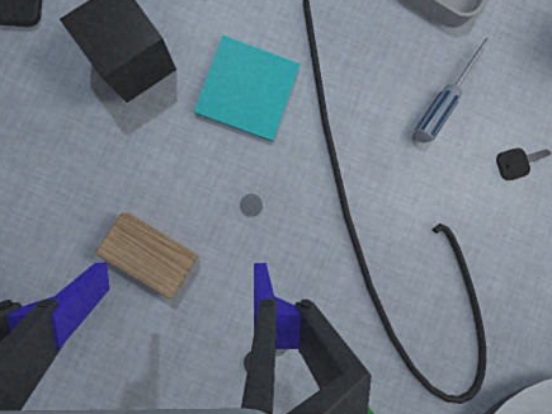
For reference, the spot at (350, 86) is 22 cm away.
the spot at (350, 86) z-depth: 22 cm
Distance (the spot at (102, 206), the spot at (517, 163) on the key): 27 cm
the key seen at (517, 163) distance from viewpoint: 23 cm
